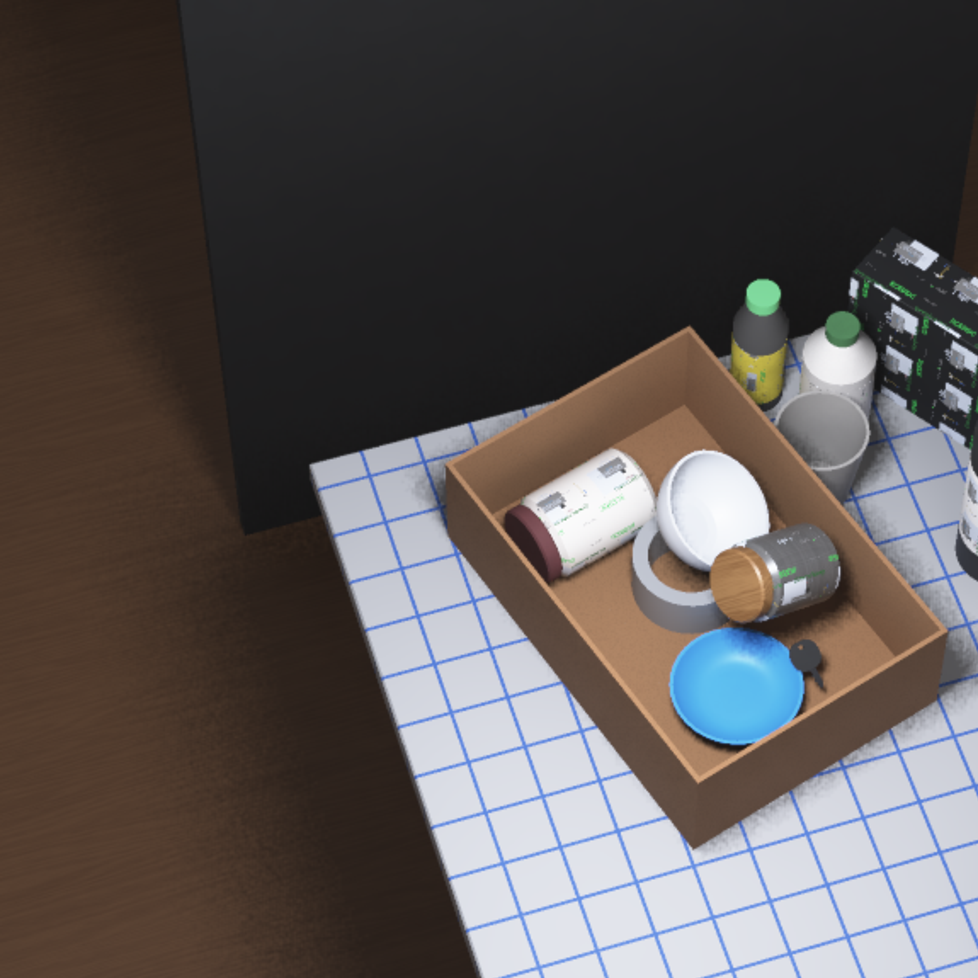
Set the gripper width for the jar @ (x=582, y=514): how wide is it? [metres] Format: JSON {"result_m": 0.08}
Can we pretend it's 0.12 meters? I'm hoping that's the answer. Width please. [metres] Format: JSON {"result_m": 0.08}
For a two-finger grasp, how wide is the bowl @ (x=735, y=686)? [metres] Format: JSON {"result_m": 0.11}
